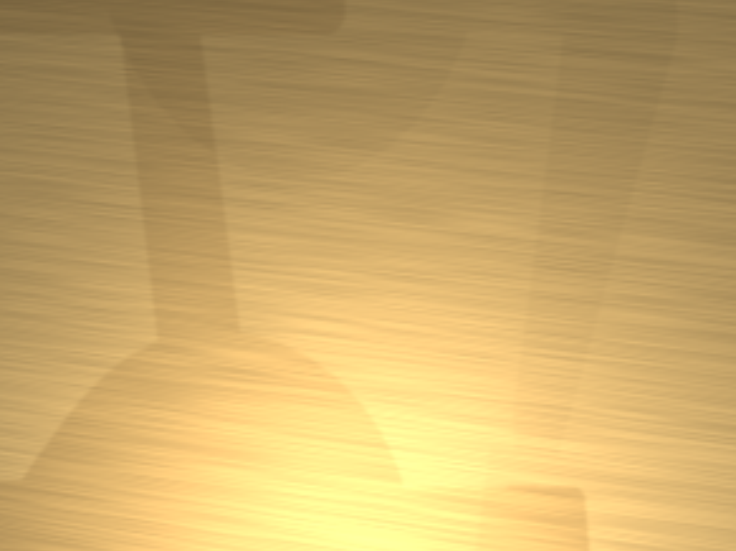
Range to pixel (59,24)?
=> 20.2 centimetres
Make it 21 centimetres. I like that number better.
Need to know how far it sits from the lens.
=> 20.2 centimetres
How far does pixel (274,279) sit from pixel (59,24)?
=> 6.8 centimetres
